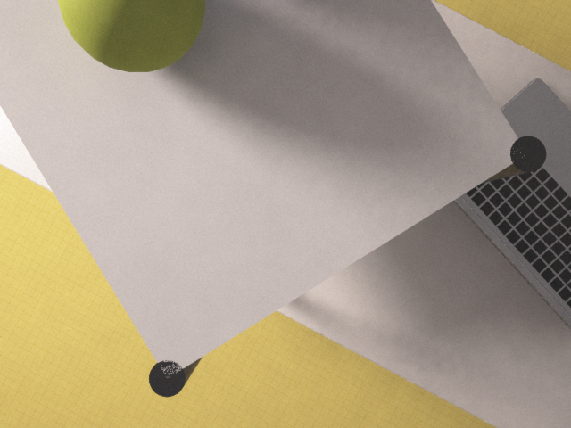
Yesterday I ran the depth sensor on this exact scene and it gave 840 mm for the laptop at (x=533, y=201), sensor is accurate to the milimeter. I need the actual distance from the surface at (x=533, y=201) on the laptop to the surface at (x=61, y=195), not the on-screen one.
746 mm
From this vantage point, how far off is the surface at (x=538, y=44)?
1642 mm
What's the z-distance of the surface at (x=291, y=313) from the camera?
849 mm
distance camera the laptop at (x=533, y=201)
840 mm
